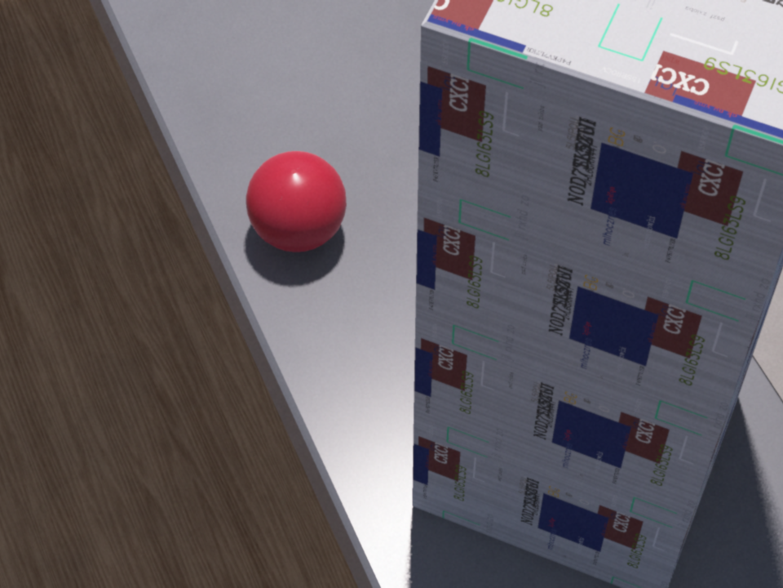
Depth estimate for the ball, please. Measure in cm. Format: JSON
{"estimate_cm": 52.5}
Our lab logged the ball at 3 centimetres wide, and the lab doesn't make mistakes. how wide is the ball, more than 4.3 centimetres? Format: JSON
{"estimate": false}
